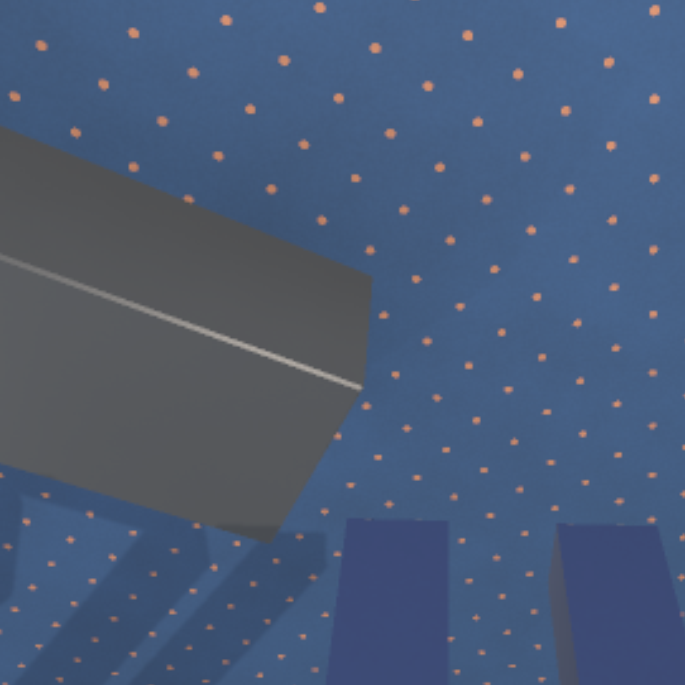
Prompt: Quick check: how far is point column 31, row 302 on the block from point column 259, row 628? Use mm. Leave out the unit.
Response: 132

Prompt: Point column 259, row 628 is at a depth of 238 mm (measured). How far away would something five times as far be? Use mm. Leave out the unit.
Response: 1190

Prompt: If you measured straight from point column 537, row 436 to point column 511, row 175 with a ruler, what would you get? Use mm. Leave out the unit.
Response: 65

